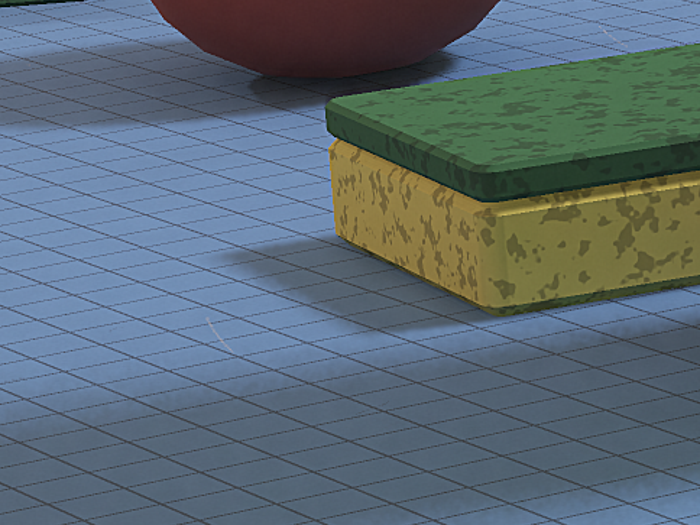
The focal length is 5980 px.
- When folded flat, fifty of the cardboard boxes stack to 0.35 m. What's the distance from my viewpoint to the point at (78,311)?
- 0.962 m.
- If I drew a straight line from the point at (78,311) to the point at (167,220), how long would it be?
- 0.067 m.
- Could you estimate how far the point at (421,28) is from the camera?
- 1.119 m.
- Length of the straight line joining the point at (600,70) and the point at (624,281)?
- 0.069 m.
